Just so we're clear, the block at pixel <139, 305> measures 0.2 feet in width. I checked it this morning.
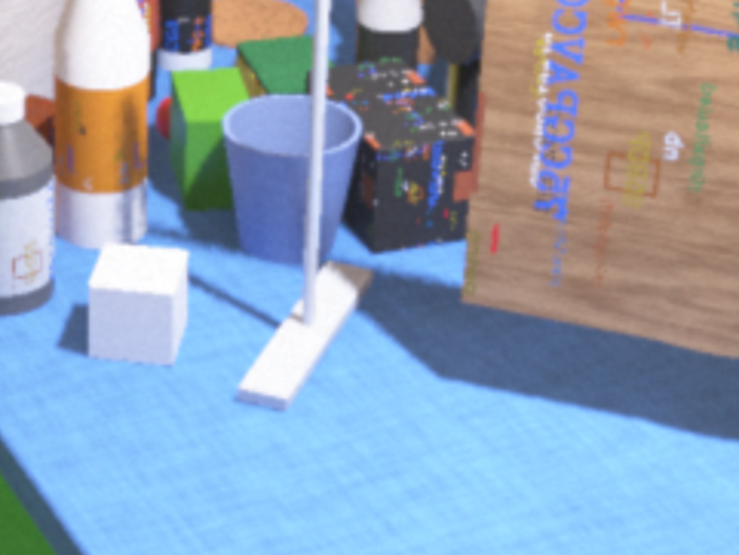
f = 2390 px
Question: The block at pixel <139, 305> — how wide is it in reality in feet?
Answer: 0.2

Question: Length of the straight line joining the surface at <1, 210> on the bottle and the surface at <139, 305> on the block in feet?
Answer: 0.4

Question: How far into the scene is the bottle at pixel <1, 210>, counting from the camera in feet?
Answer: 5.1

